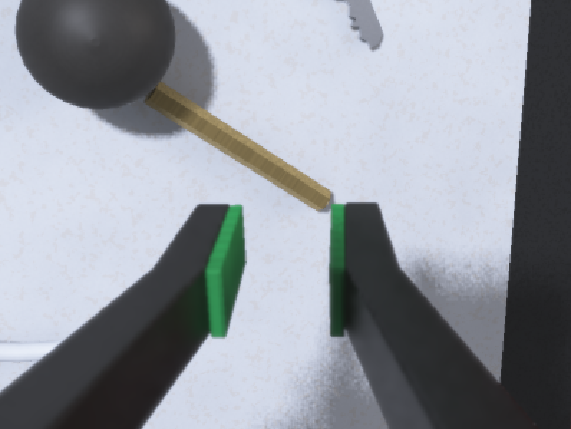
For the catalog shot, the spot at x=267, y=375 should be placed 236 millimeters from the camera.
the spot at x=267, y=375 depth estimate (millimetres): 257
